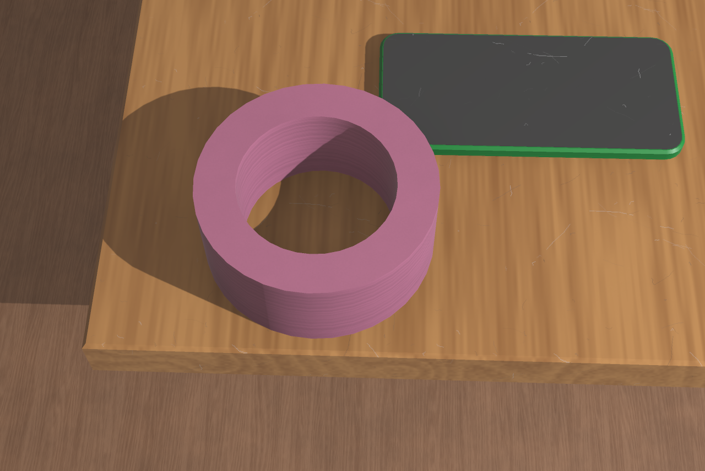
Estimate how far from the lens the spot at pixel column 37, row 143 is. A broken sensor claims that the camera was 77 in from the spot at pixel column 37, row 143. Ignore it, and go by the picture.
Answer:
57.1 in
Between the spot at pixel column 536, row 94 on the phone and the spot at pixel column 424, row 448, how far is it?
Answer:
28.3 in
